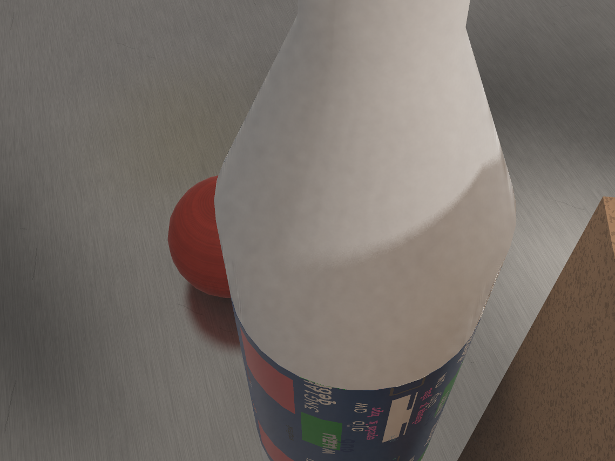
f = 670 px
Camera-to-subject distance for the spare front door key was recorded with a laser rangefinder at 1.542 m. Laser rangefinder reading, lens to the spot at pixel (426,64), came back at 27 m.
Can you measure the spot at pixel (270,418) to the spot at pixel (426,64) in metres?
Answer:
approx. 0.144 m
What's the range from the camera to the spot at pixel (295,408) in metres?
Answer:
approx. 0.199 m
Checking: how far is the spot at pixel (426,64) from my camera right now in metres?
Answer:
That 27 m doesn't fit this picture. I'd estimate 0.118 m.
